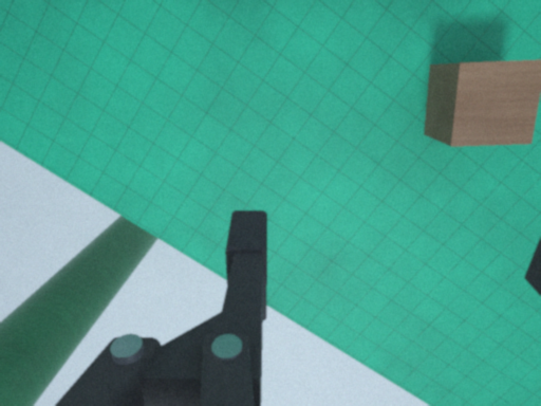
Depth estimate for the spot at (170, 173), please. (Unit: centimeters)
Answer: 24.7 cm.
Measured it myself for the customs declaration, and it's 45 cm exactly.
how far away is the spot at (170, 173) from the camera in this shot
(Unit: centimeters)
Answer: 45 cm.
